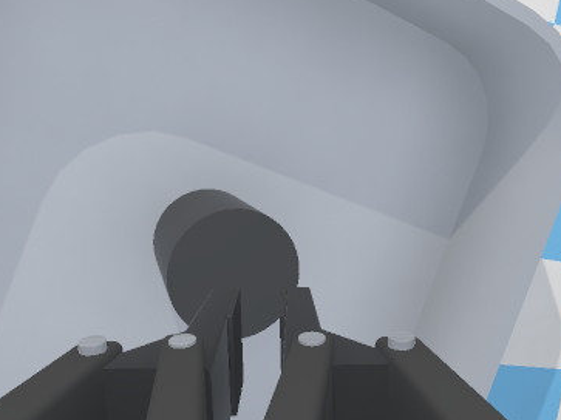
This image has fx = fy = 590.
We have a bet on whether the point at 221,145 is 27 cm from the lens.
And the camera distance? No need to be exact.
Depth: 22 cm.
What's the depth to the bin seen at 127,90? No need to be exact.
Estimated at 21 cm.
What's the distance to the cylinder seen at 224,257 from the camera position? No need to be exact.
I'd say 17 cm.
